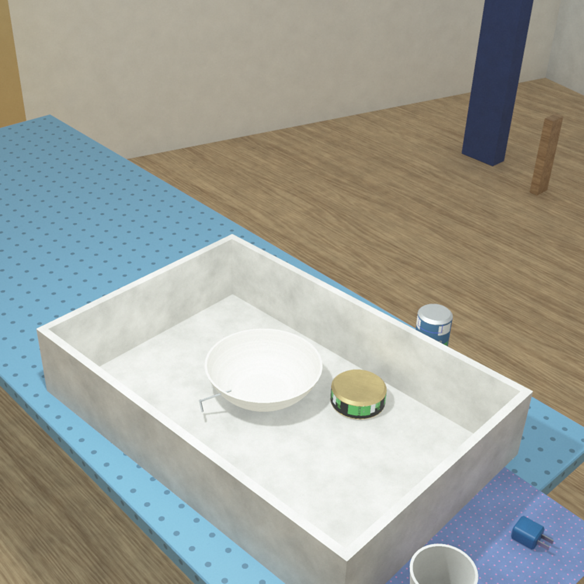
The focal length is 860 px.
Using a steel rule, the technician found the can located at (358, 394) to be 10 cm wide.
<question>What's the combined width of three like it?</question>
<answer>That comes to 30 cm.</answer>
